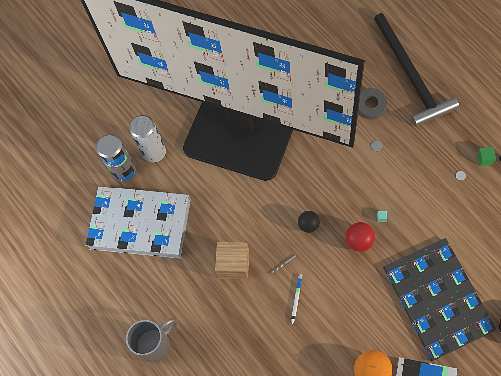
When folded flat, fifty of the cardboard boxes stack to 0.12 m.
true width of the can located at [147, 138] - 0.05 m
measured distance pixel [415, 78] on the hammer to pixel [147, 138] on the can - 0.62 m
